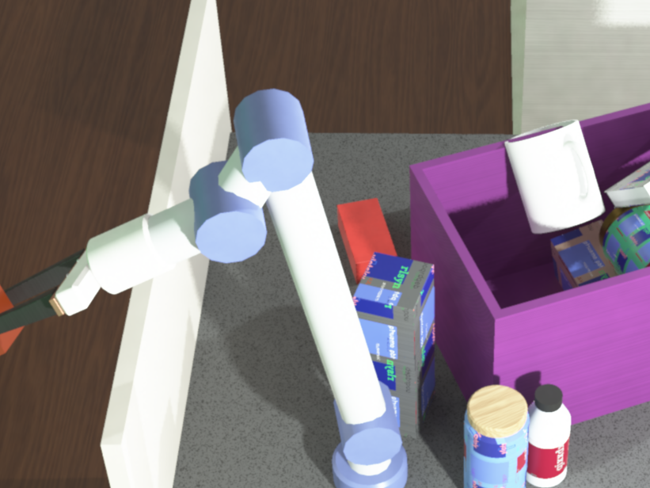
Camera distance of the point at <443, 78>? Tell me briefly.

Estimated at 11.9 ft.

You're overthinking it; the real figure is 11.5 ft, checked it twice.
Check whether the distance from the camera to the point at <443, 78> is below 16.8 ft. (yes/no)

yes

